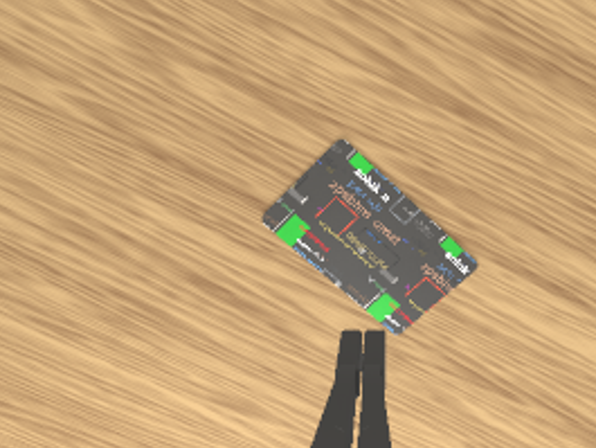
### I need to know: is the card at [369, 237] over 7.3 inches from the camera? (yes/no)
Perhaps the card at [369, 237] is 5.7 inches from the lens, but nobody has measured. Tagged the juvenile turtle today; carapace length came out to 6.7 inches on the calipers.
Yes

